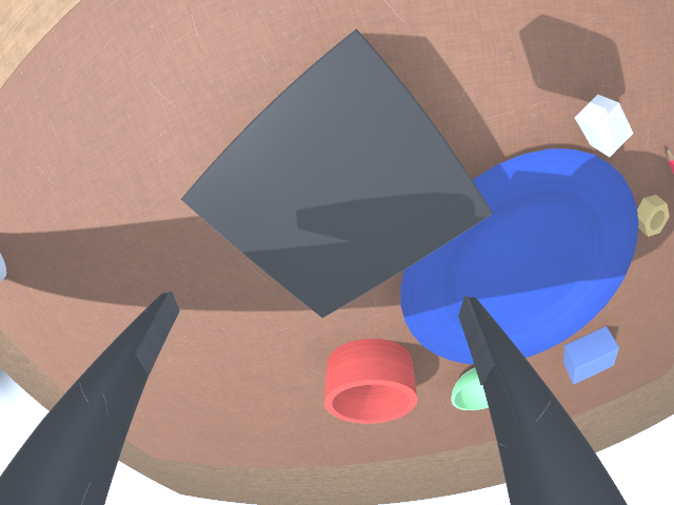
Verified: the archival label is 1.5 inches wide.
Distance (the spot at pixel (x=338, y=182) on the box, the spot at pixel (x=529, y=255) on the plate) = 7.4 inches
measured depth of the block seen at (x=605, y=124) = 6.2 inches
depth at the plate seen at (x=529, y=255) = 9.8 inches
